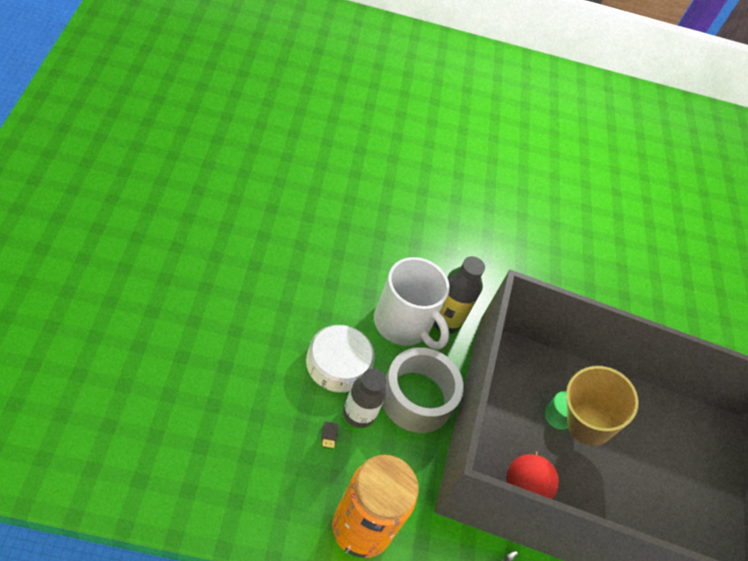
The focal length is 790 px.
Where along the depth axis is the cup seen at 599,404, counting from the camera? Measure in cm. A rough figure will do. Depth: 102 centimetres.
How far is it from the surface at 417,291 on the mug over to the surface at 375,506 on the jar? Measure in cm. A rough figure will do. Around 38 centimetres, point to point.
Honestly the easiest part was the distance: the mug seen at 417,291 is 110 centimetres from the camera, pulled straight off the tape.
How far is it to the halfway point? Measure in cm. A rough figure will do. It works out to 55 centimetres.
